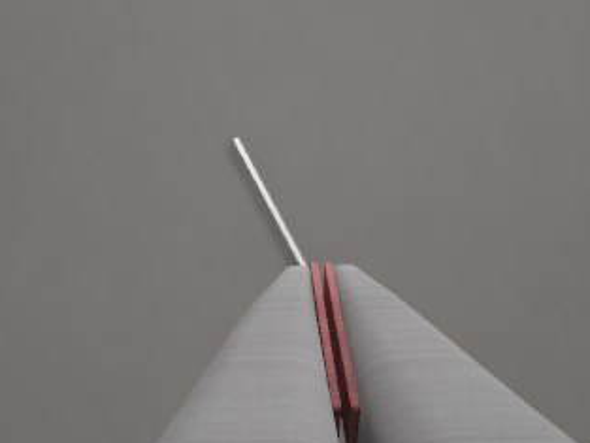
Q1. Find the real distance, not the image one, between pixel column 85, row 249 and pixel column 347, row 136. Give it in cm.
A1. Estimated: 10.2 centimeters.

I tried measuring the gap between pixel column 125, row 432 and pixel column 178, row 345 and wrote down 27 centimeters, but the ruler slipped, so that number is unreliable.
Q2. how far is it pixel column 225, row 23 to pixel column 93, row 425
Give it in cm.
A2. Estimated: 15 centimeters.

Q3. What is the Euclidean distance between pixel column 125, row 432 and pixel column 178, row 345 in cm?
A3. Estimated: 3.4 centimeters.

